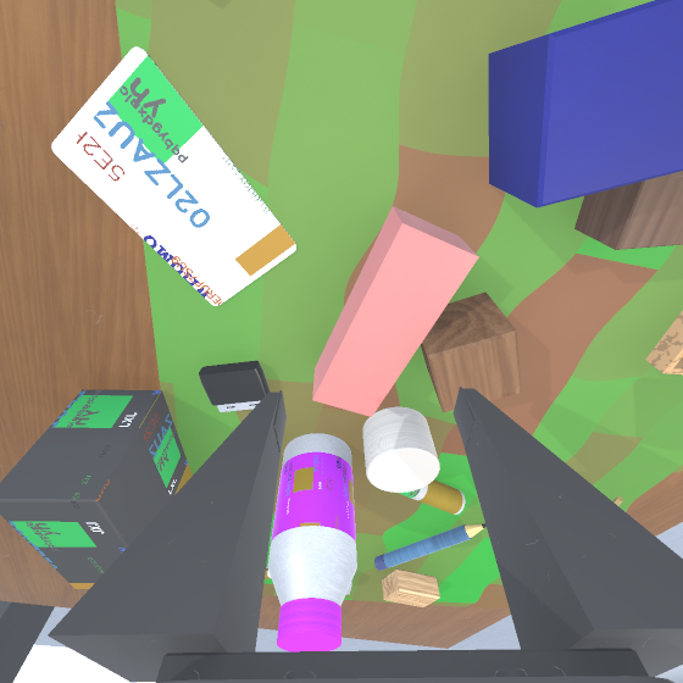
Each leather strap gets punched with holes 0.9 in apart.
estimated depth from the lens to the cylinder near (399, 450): 7.4 in.
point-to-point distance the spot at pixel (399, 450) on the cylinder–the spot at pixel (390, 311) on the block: 3.4 in.
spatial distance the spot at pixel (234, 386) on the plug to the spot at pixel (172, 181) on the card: 4.1 in.
